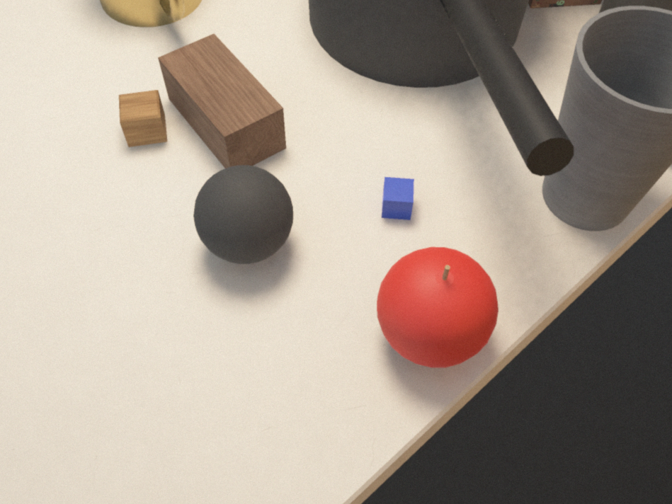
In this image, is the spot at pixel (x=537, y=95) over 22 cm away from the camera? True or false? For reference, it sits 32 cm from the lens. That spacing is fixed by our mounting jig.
True
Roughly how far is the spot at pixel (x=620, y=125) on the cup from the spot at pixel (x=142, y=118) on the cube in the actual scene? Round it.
28 cm
